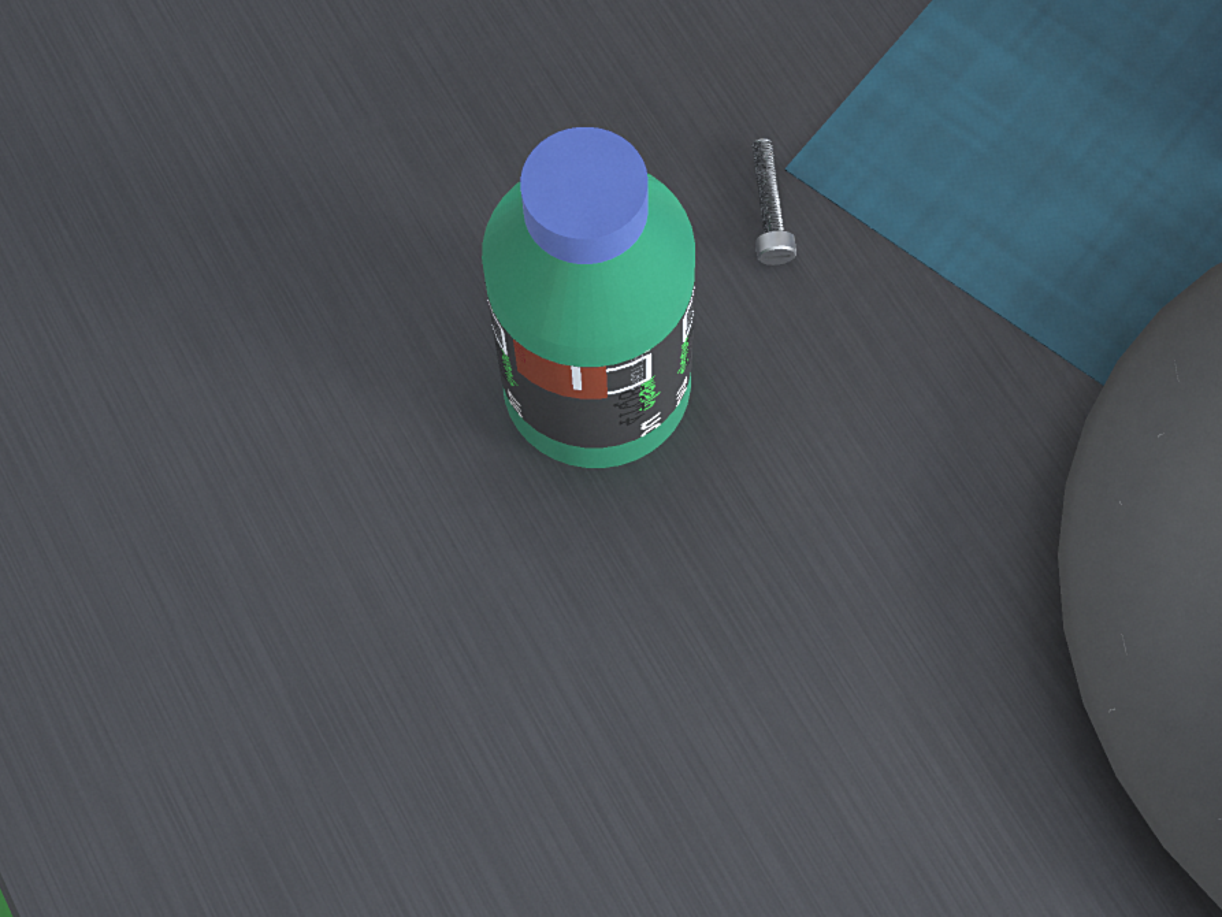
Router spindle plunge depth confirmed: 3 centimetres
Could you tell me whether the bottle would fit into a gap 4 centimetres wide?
Nope.

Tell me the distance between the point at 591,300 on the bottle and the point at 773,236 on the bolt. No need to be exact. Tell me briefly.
The distance is about 11 centimetres.

